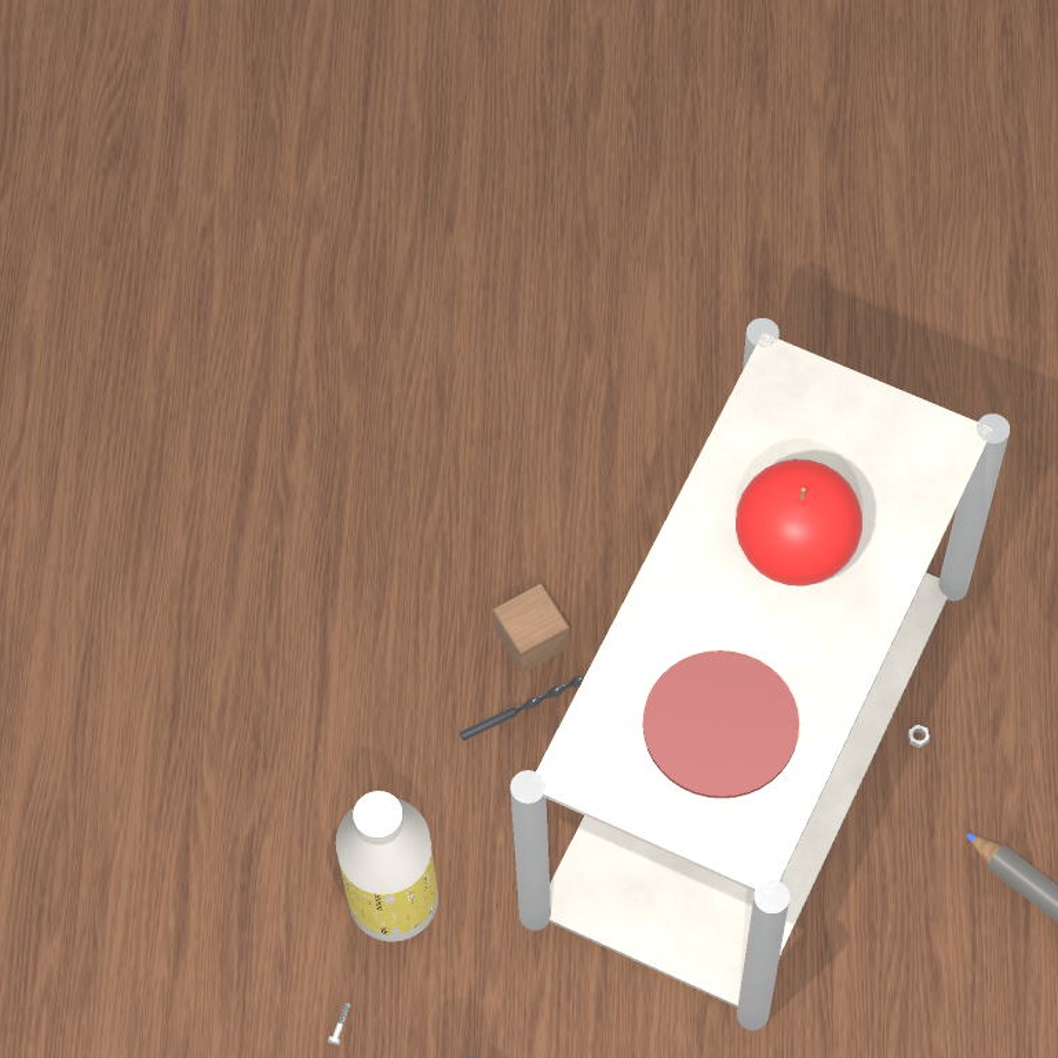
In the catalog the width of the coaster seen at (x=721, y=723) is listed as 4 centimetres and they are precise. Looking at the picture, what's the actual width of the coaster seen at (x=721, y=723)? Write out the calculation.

Actual span = 4.0 cm, as given
Answer: 4.0 cm
